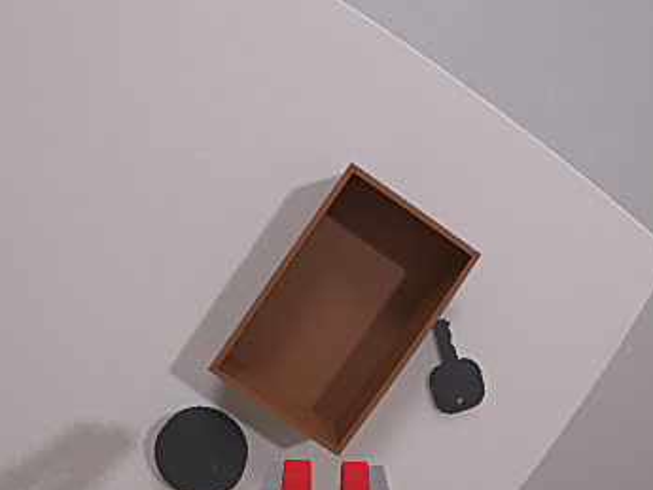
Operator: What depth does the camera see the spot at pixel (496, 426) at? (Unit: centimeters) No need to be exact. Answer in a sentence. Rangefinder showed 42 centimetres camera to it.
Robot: It's 42 centimetres, as stated.
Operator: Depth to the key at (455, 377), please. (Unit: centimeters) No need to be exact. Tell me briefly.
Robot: 42 centimetres from the camera.
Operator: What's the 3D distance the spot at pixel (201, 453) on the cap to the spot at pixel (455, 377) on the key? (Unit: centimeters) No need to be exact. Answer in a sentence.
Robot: I get 19 centimetres.
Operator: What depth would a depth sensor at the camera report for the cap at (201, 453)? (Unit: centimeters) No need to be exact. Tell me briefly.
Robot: Depth: 40 centimetres.
